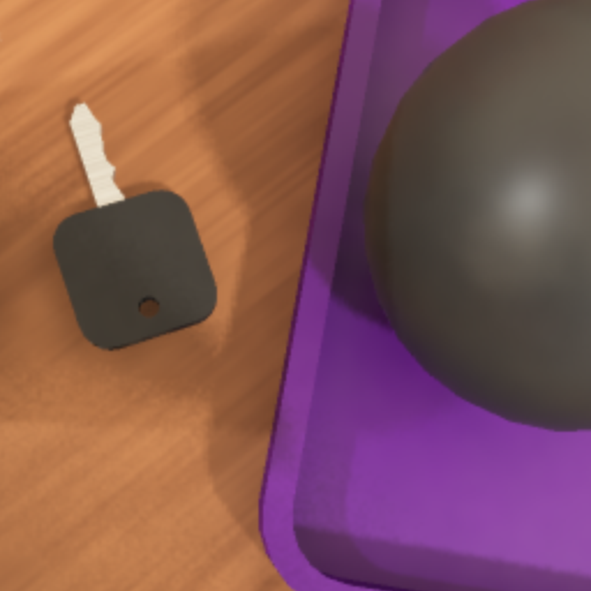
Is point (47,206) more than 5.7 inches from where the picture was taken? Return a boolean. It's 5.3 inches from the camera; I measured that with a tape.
false

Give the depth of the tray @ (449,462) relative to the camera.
Seen from the camera, the tray @ (449,462) lies at a depth of 5.1 inches.

